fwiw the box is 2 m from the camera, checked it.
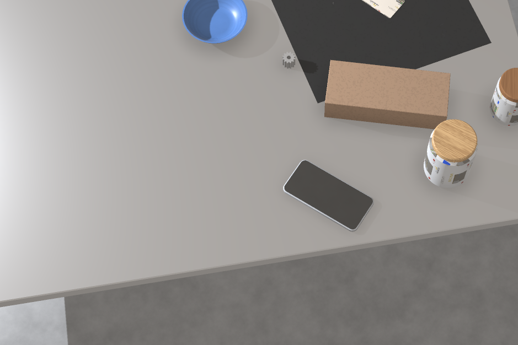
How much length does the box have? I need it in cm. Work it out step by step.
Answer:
Depth = 200.0 cm, as given
Opposite edges: (326, 88), (448, 101)
Span in the image = sqrt((448 - 326)**2 + (101 - 88)**2) = 123 px
Focal length ~ 1090 px
Actual span = depth * span in the image / focal length = 200.0 * 123 / 1090 = 22.6 cm
